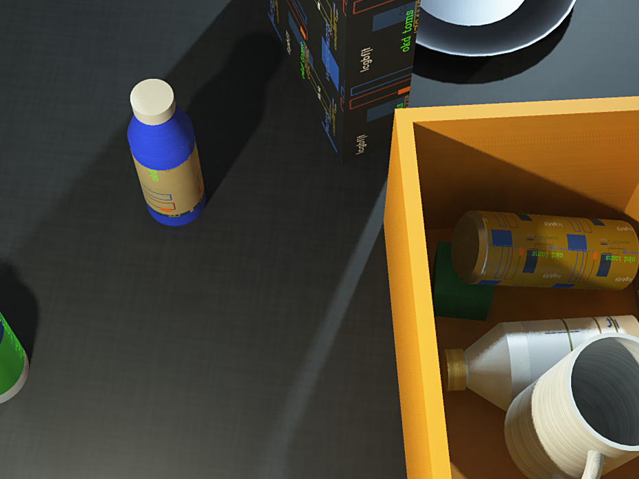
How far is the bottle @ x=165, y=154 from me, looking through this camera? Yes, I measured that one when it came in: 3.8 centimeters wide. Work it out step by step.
Actual size ≈ 3.8 cm (from the question)
Opposite edges: (134, 160), (196, 143)
Apparent size = √((196 - 134)² + (160 - 143)²) = 64 px
Focal length ≈ 1200 px
Distance from the camera = focal length × actual size / apparent size = 1200 × 3.8 / 64 = 71.2 cm
